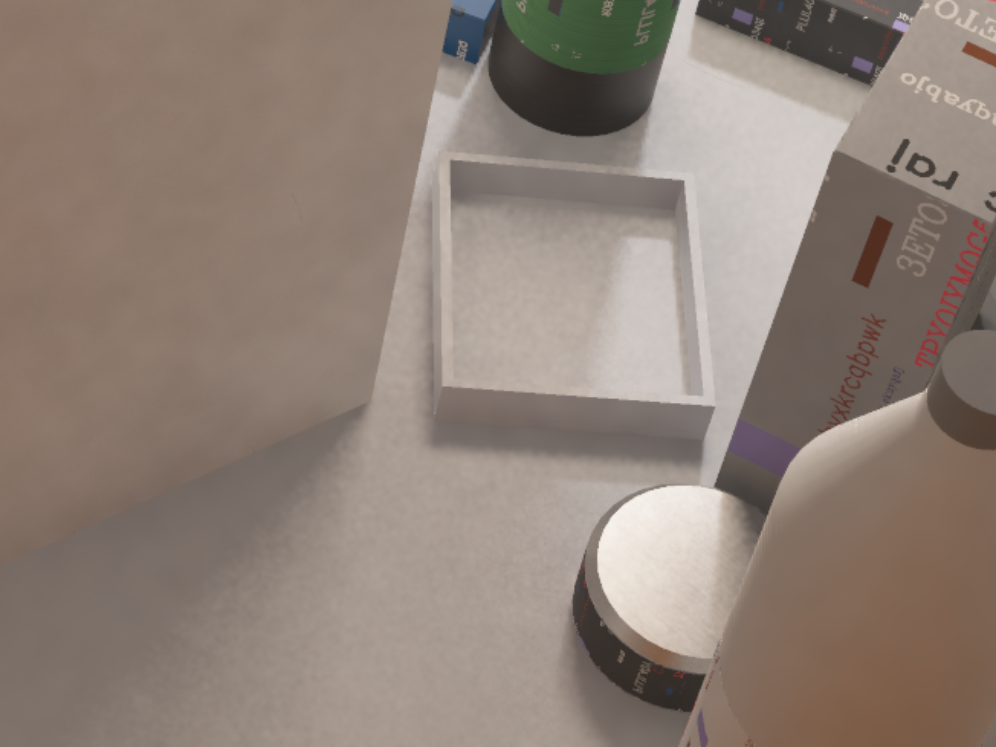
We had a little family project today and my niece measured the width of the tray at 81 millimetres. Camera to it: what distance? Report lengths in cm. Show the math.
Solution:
Actual span ≈ 8.1 cm, as given
Edge pixels: (433, 285), (704, 304)
Span in pixels = √((704 − 433)² + (304 − 285)²) = 272 px
Focal length ≈ 2860 px
Distance = focal length × actual span ÷ span in pixels = 2860 × 8.1 ÷ 272 = 85.2 cm
